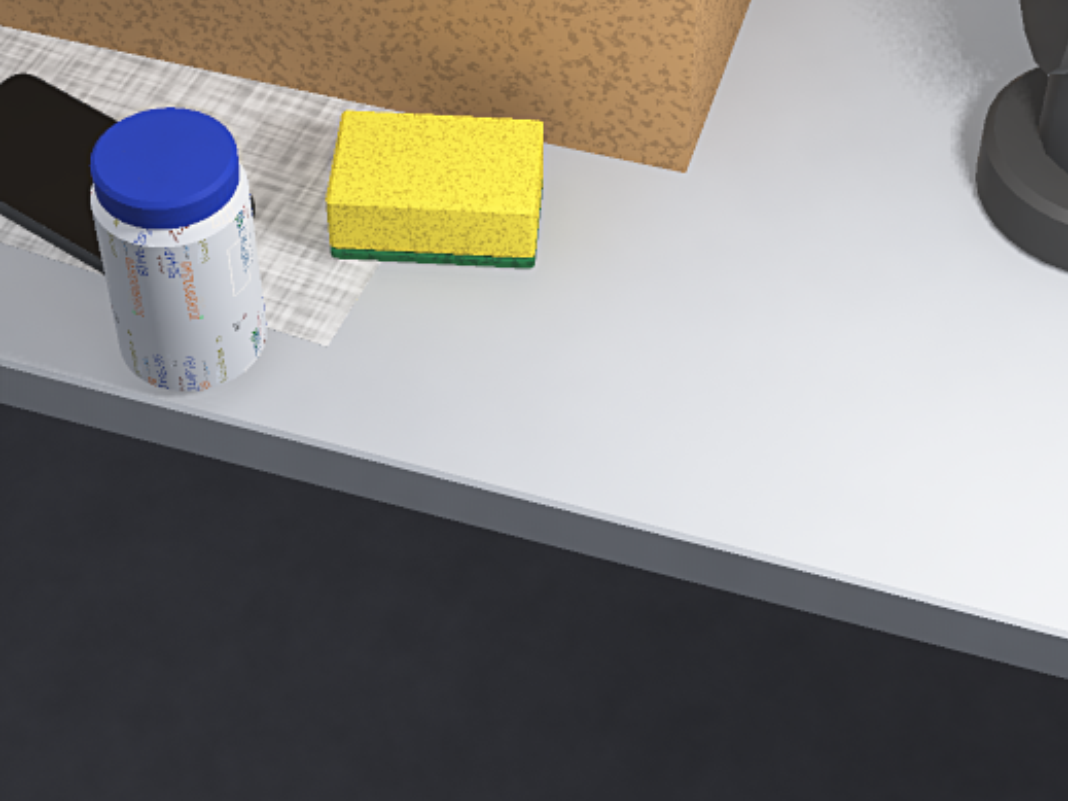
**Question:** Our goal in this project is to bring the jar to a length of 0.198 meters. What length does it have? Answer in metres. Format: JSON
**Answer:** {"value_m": 0.117}

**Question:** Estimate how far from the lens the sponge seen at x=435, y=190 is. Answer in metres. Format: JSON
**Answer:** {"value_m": 1.004}

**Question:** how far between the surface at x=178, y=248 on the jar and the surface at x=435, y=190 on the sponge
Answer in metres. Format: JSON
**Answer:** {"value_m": 0.136}

